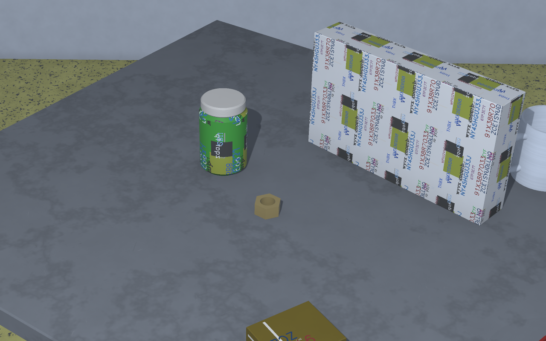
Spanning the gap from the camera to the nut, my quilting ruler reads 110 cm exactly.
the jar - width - 6.2 cm.
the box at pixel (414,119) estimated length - 28.7 cm.
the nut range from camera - 110 cm.
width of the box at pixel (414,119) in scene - 17.5 cm.
